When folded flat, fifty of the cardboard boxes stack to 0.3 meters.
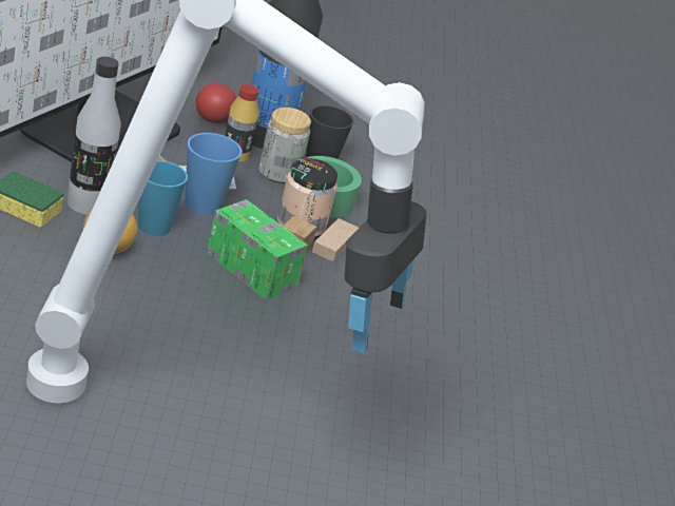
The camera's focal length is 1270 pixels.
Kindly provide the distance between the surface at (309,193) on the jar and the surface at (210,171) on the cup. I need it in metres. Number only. 0.15
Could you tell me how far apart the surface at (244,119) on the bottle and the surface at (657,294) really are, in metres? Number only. 0.7
